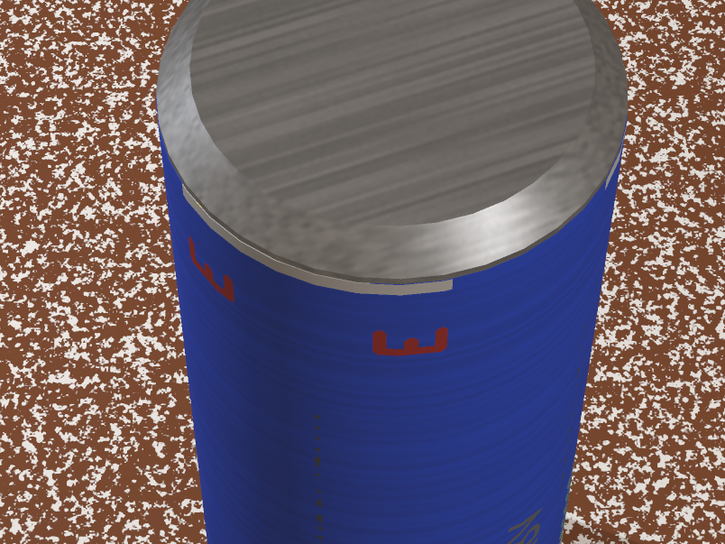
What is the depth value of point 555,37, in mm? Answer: approx. 253 mm
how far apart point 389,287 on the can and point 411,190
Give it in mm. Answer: approx. 11 mm
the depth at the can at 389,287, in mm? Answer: approx. 240 mm
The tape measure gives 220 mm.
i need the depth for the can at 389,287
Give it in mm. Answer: 220 mm
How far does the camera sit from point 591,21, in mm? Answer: approx. 235 mm
